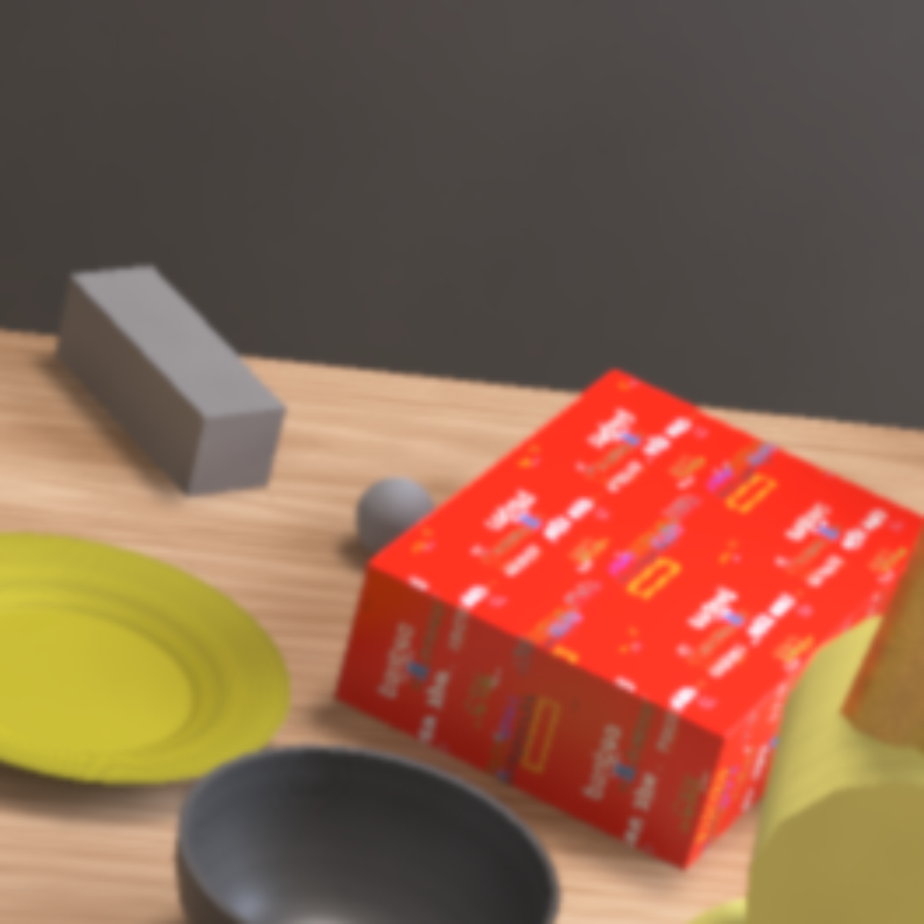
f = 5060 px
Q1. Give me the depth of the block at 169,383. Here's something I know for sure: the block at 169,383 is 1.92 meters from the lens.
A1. 1.92 meters

